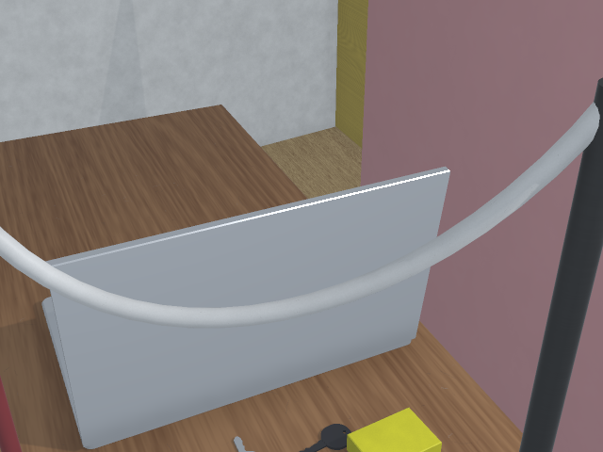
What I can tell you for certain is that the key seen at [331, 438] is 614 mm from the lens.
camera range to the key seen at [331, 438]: 614 mm
